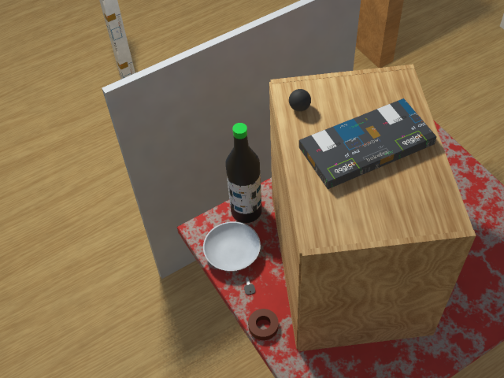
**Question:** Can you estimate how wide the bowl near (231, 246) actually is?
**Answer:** 0.4 feet

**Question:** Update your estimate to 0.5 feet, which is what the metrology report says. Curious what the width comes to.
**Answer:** 0.5 feet

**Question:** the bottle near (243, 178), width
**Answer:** 0.3 feet

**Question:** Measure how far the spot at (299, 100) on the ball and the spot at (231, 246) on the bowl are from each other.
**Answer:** 1.8 feet

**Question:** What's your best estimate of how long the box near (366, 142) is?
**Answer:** 0.9 feet

